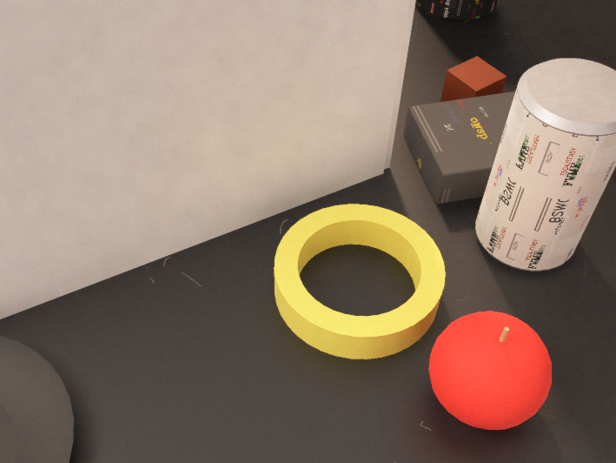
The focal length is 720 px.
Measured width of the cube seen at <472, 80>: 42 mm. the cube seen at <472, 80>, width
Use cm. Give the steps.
Actual size: about 4.2 cm (as stated)
There's nothing to calculate: the width is 4.2 cm.
